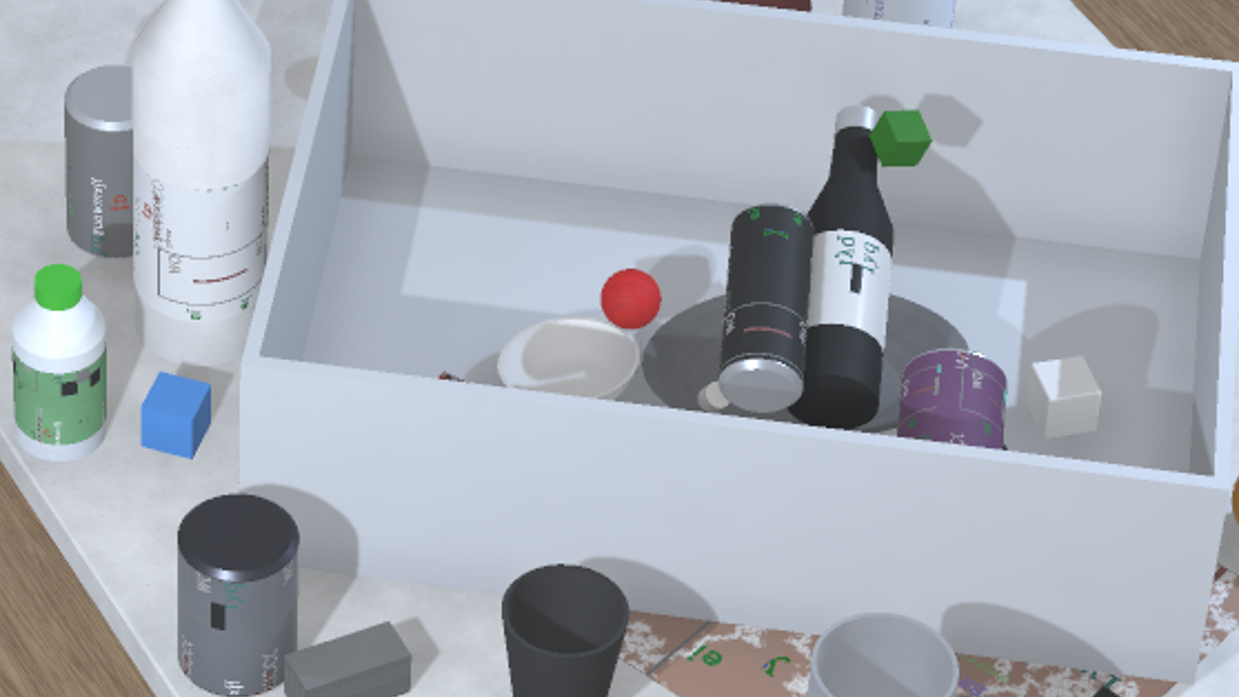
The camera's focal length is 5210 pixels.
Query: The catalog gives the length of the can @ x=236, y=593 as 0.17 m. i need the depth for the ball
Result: 4.58 m.
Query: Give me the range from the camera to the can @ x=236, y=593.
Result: 4.24 m.
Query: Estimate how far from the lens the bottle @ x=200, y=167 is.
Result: 4.48 m.
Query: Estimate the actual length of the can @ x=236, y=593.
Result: 0.17 m.
